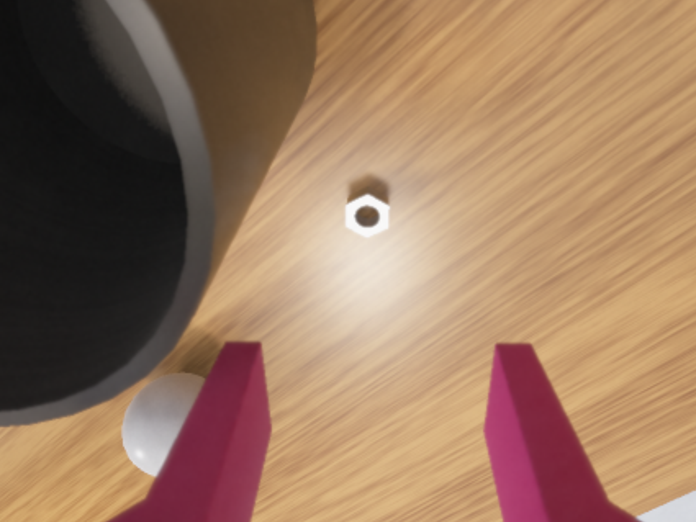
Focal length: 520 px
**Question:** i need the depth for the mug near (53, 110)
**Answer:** 14.6 centimetres

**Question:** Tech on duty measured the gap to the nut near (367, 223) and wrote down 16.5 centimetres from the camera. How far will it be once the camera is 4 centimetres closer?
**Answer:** 12.5 centimetres

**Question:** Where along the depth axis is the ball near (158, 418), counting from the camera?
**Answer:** 18.2 centimetres

